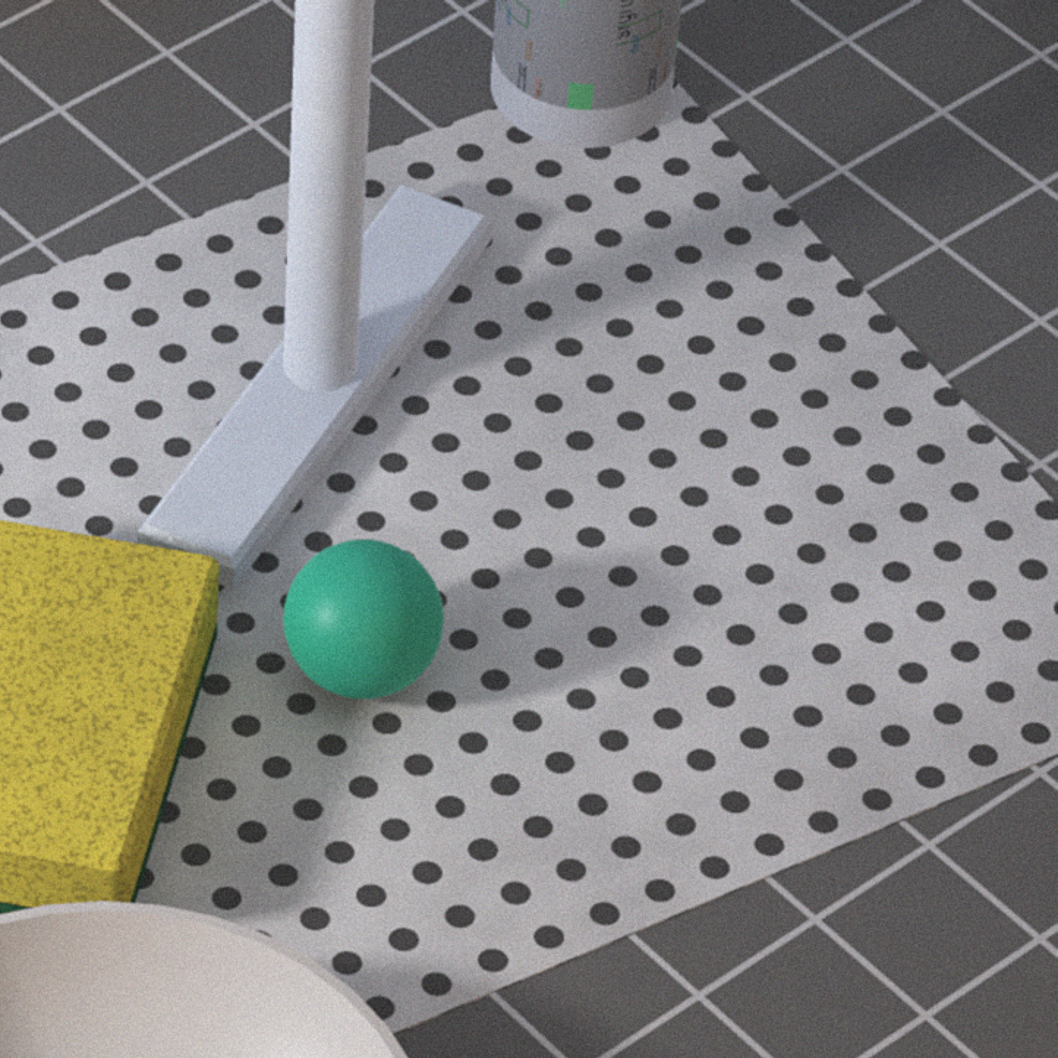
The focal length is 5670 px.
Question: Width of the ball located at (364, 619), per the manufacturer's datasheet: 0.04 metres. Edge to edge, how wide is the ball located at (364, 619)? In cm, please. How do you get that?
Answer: Actual size = 4.0 cm, as given
There's nothing to calculate: the width is 4.0 cm.
